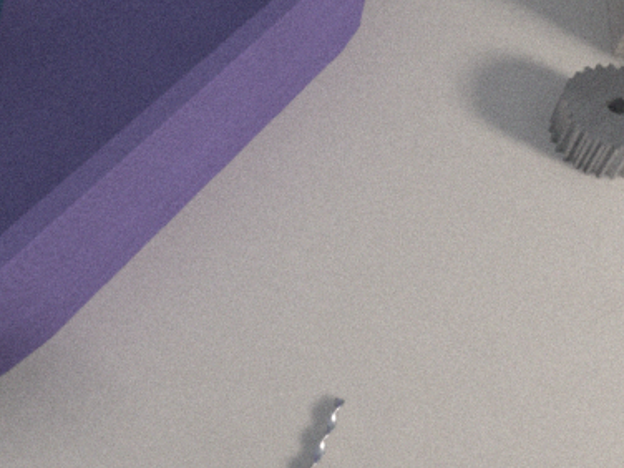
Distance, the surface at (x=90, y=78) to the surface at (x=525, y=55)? 6.8 inches.
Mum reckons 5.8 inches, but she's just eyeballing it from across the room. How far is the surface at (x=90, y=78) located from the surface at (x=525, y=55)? 6.8 inches.
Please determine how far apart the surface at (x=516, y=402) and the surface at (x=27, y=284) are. 5.8 inches.
